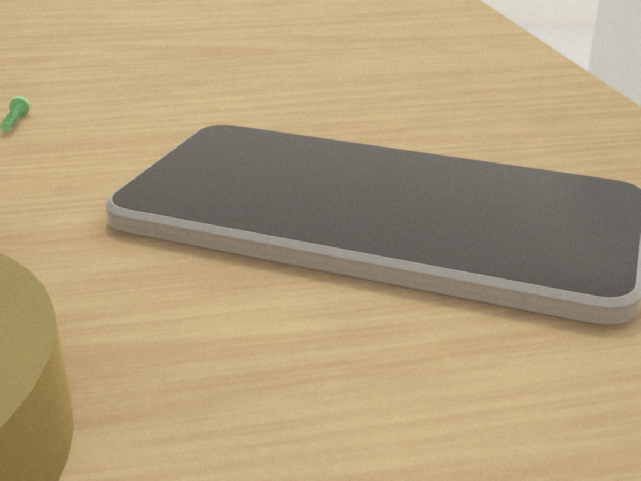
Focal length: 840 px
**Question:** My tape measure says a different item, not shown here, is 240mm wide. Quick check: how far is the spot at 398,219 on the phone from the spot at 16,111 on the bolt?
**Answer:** 166mm.

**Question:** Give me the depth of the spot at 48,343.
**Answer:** 157mm.

